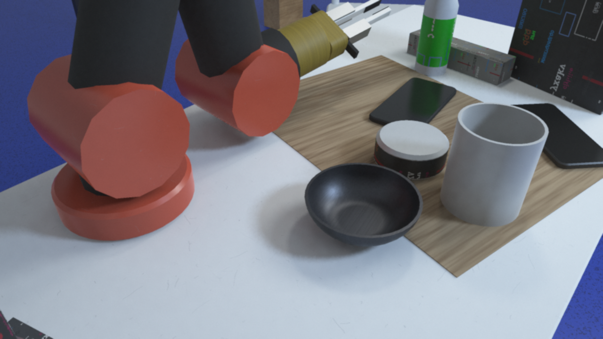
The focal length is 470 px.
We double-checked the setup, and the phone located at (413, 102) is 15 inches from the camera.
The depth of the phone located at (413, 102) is 15 inches.
